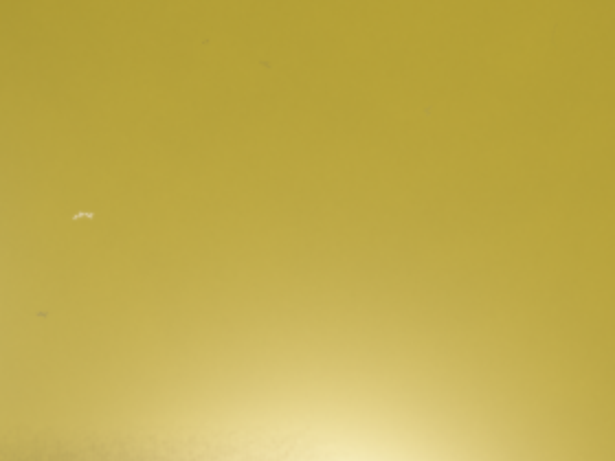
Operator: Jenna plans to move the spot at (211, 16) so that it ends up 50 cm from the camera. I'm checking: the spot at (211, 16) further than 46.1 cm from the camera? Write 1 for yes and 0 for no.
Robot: 0
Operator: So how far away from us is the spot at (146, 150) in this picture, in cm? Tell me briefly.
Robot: The depth is 30 cm.
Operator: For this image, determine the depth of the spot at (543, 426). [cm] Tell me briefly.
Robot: Somewhere near 27.9 cm.
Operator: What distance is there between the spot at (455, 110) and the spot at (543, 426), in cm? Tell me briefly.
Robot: It's about 8.7 cm.
